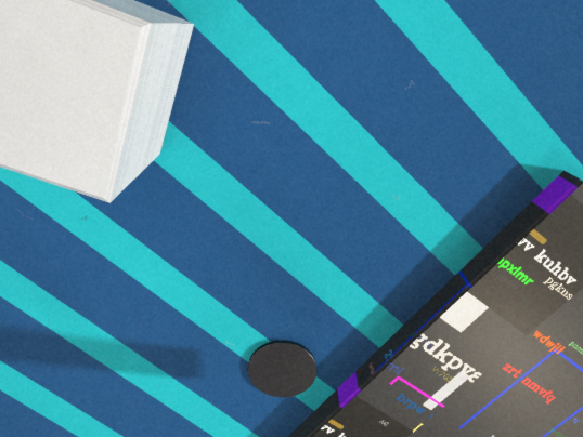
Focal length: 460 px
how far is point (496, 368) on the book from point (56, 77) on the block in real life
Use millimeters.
Close to 158 millimeters.
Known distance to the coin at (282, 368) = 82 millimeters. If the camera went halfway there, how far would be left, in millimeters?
That would be 41 millimeters.
